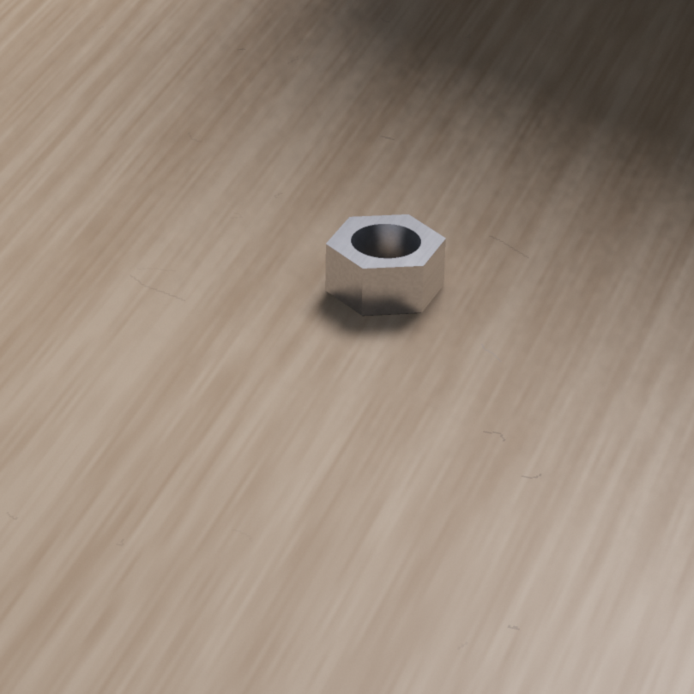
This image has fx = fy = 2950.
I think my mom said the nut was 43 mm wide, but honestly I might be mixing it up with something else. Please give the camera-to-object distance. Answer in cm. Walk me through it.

True size: about 2.2 cm
Opposite edges: (326, 265), (443, 265)
Size in the image = 443 - 326 = 117 px
Distance from the camera = focal length * true size / size in the image = 2950 * 2.2 / 117 = 55.5 cm
